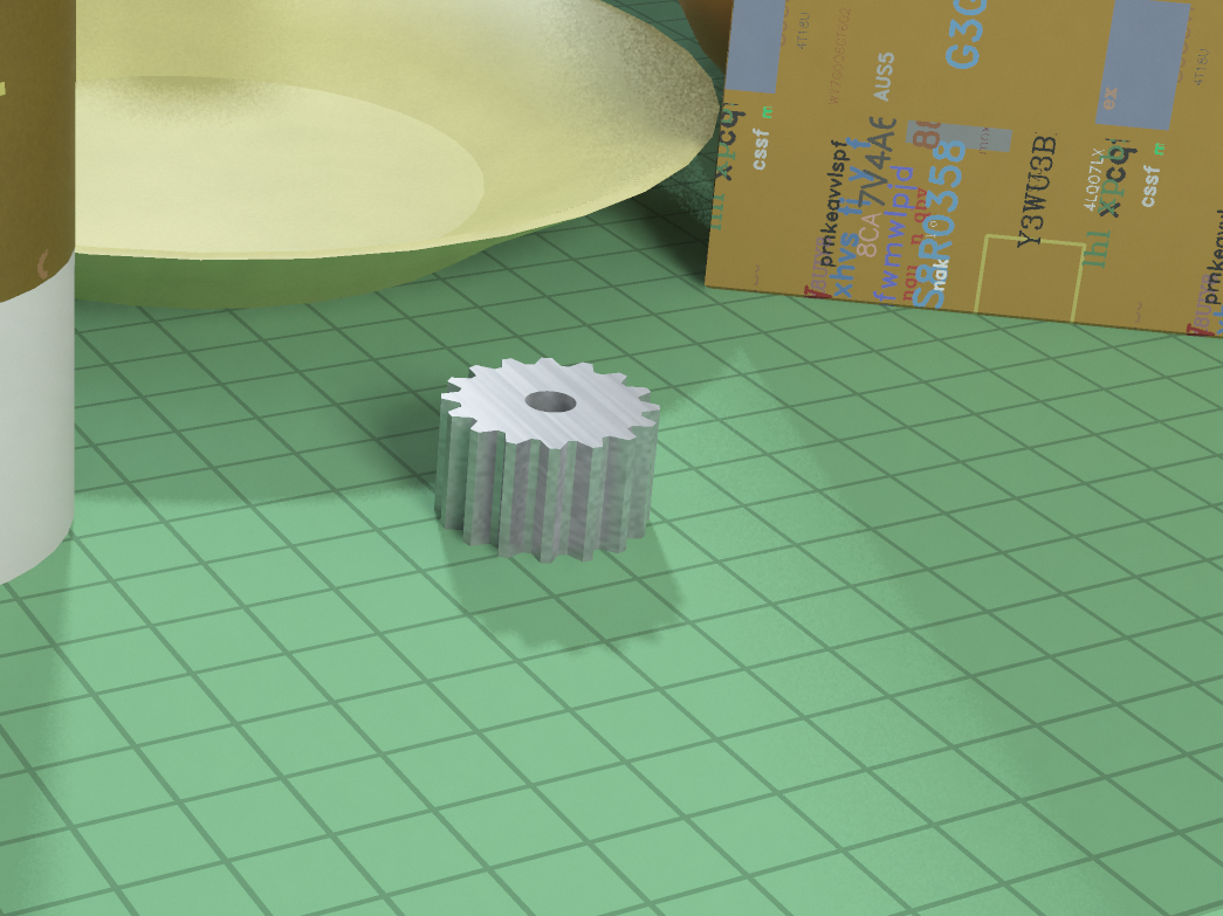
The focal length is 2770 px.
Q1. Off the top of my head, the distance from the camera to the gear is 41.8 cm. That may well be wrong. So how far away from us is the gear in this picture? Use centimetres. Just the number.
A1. 37.3

